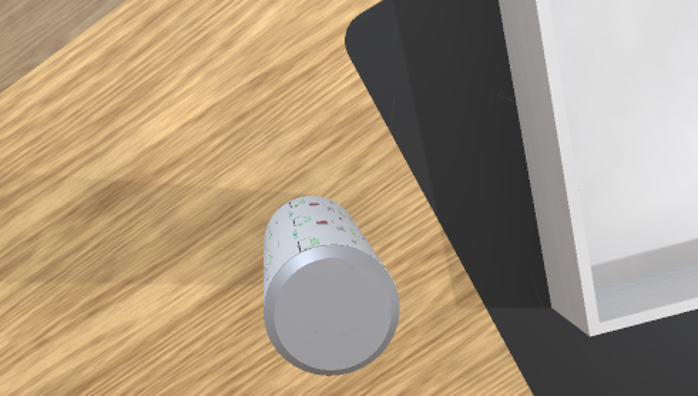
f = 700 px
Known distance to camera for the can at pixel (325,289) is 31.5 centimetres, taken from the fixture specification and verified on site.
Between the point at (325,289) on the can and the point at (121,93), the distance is 21.8 centimetres.
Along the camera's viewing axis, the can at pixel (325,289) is 31.5 centimetres out.
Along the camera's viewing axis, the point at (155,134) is 45.3 centimetres out.
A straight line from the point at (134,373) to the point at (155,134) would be 16.8 centimetres long.
